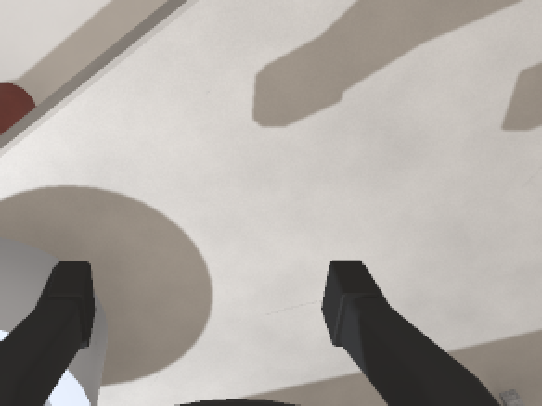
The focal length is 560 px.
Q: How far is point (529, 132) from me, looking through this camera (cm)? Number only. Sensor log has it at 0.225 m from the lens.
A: 22.5
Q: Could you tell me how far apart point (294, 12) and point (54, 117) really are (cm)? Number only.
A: 9.3
